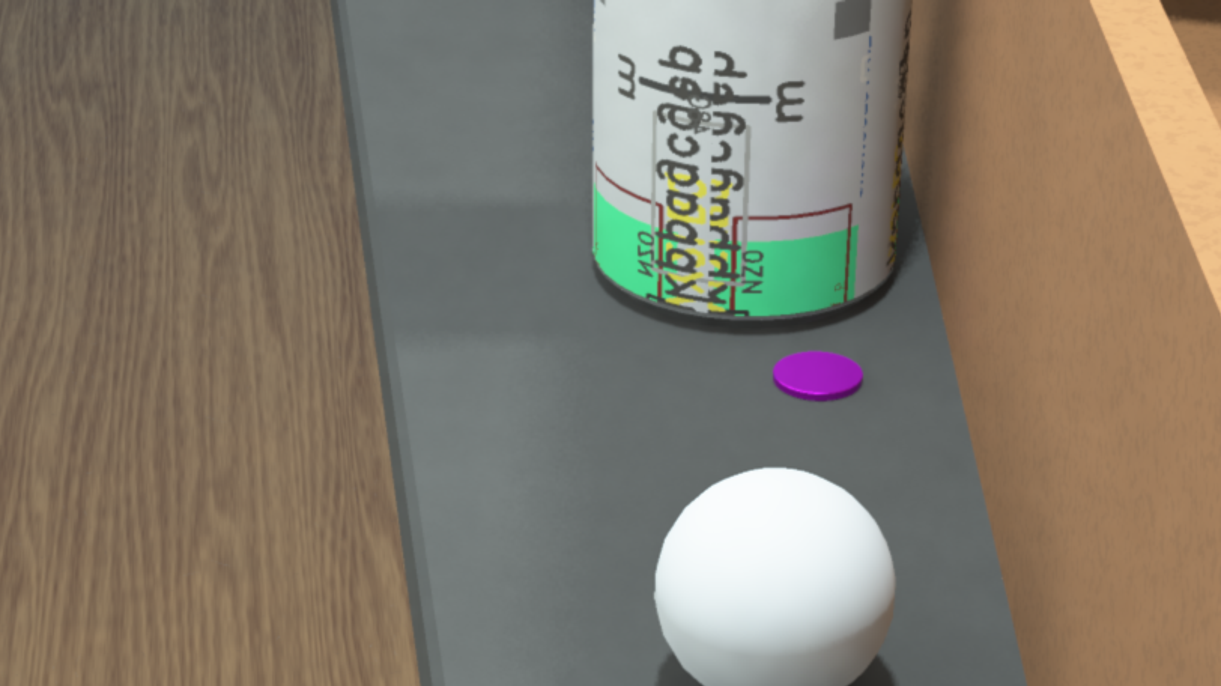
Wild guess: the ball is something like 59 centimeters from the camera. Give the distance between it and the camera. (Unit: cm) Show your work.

Actual size ~ 3.9 cm
Endpoints: (690, 505), (859, 674)
Size in the image = sqrt((859 - 690)**2 + (674 - 505)**2) = 239 px
Focal length ~ 2790 px
Distance = focal length * actual size / size in the image = 2790 * 3.9 / 239 = 45.5 cm
